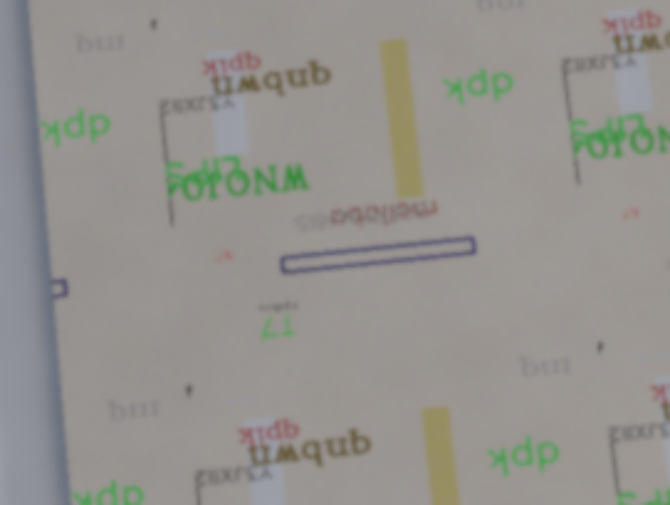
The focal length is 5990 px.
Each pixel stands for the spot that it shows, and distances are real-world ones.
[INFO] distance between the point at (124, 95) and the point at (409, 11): 48 mm
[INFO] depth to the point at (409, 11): 968 mm
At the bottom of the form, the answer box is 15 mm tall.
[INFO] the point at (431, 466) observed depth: 934 mm
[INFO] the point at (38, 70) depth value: 966 mm
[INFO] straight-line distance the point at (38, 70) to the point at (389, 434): 86 mm
